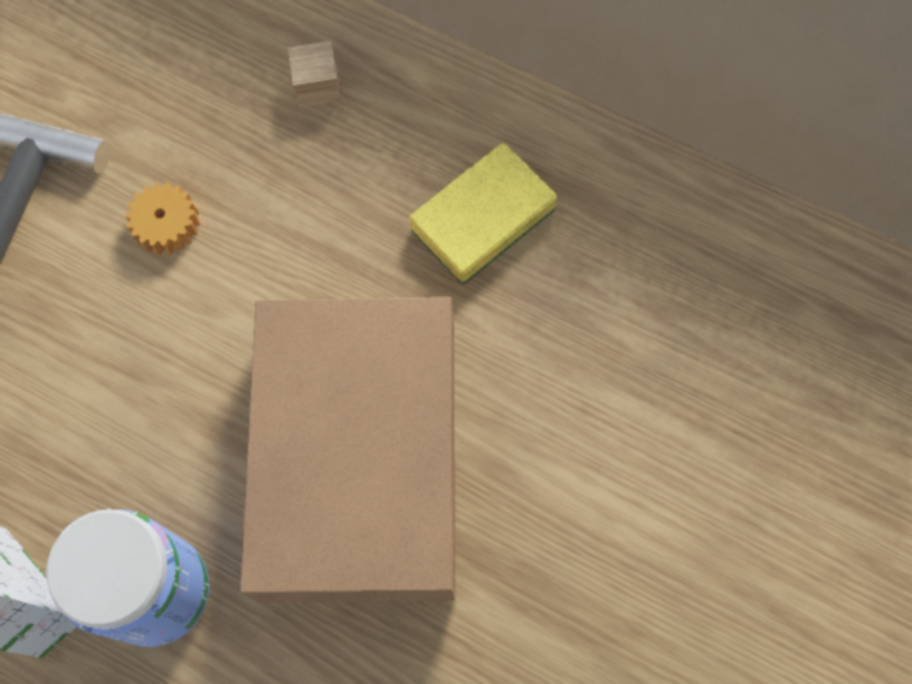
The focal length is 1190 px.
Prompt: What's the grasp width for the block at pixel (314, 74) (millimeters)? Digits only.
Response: 35

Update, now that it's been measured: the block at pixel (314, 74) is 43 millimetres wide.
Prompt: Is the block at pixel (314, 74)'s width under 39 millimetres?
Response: Nope

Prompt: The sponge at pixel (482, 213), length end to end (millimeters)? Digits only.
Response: 122

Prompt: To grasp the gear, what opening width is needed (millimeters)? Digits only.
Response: 63

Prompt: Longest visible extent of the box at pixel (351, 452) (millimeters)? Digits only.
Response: 258

